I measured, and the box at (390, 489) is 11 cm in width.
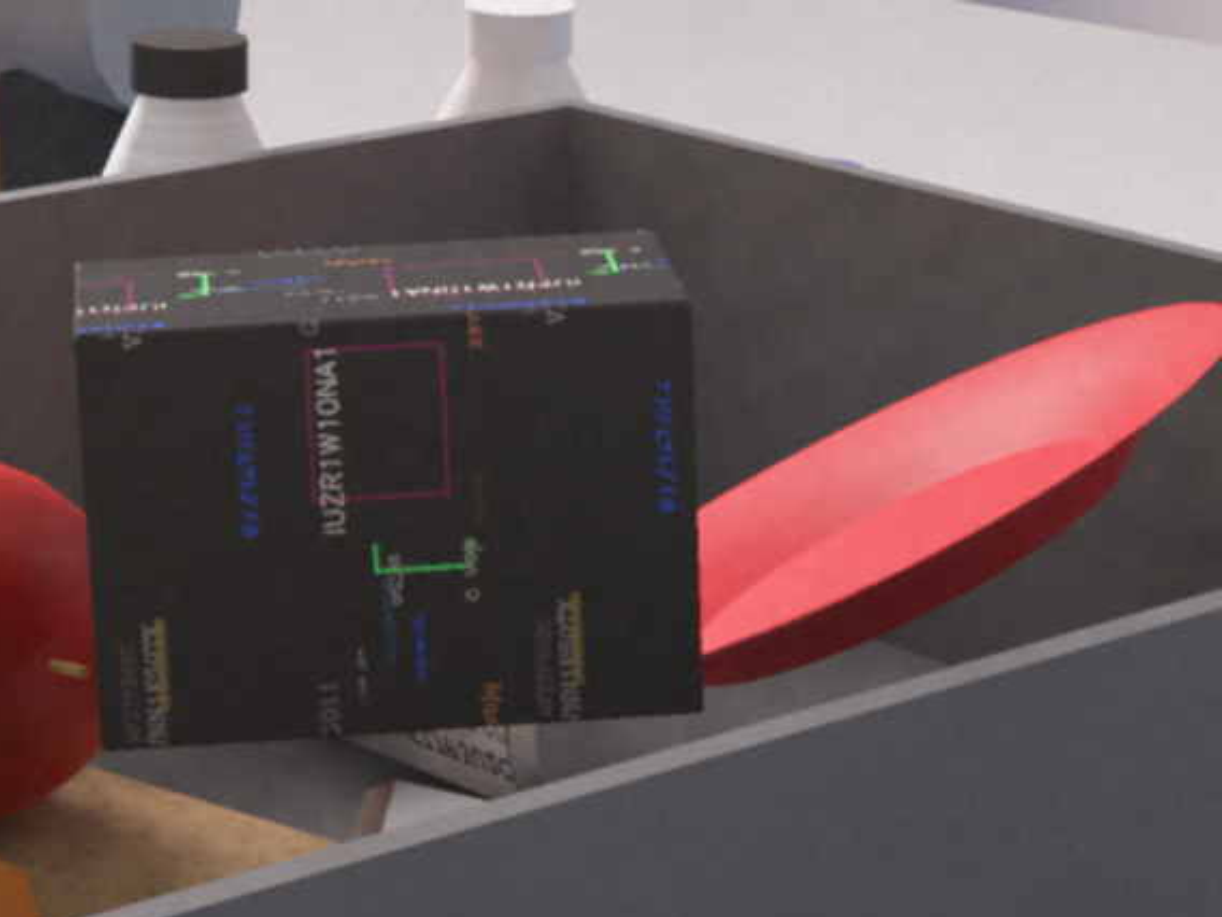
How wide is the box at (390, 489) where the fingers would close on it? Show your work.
Actual size = 11.0 cm (as stated)
So the width is 11.0 cm.
